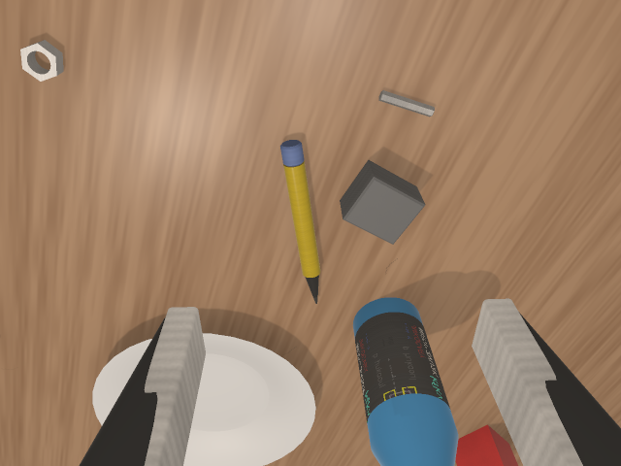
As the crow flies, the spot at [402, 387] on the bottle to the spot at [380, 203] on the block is 104 mm.
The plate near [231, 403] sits 379 mm from the camera.
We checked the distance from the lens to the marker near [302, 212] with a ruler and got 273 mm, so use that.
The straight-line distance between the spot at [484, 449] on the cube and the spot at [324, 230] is 251 mm.
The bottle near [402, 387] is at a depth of 262 mm.
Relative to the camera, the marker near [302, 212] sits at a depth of 273 mm.
